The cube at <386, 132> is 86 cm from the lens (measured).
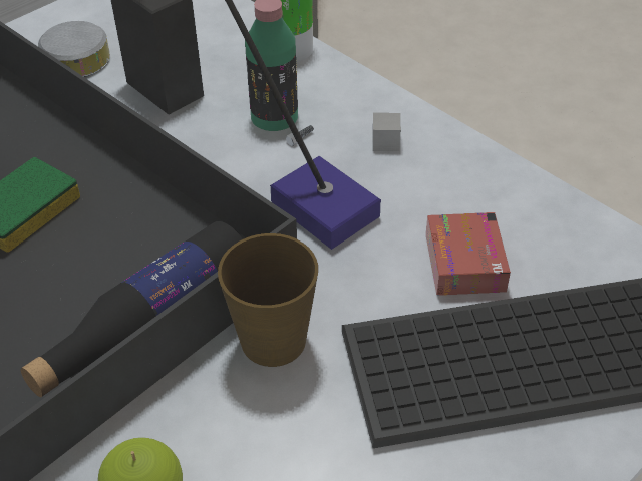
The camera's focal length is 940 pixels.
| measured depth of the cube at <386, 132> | 86 cm |
